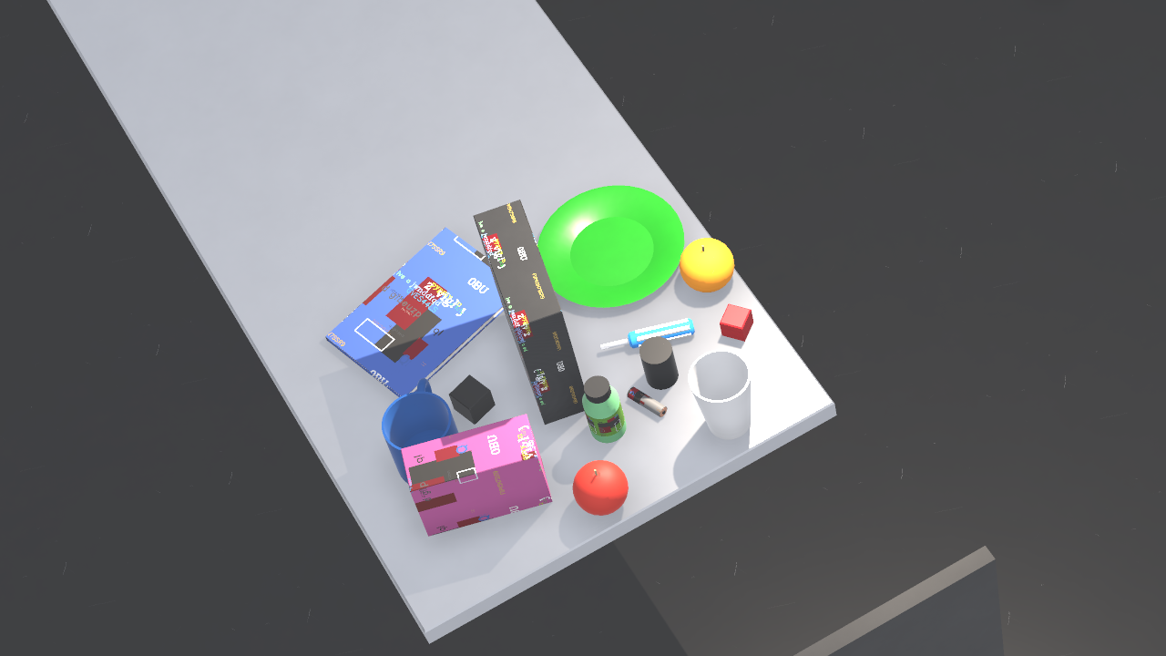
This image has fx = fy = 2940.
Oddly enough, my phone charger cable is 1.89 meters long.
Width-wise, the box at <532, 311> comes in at 0.06 meters.
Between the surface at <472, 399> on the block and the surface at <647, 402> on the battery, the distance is 0.21 meters.
